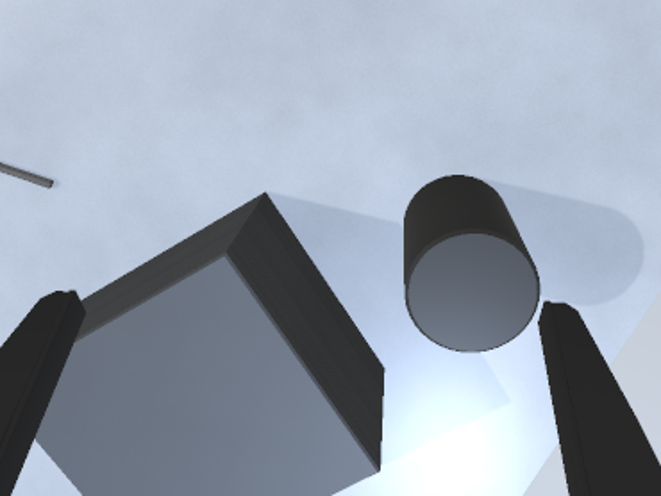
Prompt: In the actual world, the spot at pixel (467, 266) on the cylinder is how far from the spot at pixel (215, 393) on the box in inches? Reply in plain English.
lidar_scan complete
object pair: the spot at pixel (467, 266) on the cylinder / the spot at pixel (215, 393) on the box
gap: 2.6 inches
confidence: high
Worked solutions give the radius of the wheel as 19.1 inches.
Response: 2.6 inches

